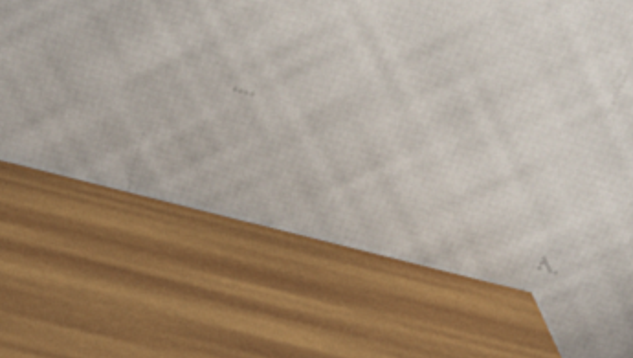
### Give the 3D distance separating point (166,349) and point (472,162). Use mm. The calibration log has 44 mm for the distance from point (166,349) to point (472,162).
44 mm

